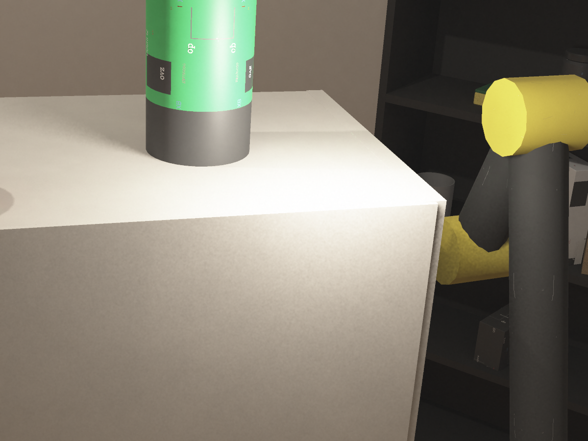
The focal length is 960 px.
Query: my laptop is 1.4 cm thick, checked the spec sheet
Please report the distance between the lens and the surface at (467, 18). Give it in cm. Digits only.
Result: 213.9
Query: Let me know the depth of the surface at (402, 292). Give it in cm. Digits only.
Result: 65.5
